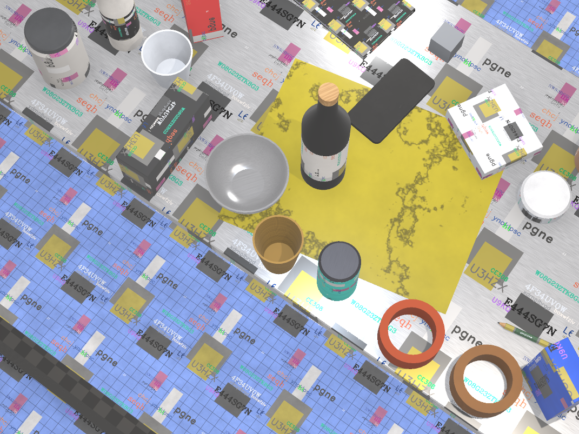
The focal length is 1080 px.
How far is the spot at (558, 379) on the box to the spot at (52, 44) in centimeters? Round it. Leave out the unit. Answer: 95
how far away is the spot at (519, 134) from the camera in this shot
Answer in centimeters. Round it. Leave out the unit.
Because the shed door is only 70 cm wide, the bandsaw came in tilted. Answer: 181
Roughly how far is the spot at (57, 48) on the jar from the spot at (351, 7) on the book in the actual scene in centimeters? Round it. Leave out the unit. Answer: 53
